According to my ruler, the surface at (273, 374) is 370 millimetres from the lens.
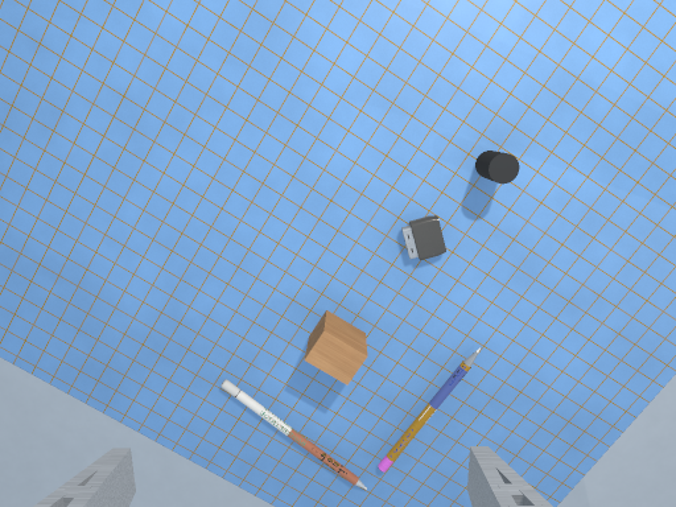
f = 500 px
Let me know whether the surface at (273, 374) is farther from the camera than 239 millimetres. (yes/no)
yes

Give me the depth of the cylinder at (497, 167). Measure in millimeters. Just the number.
297

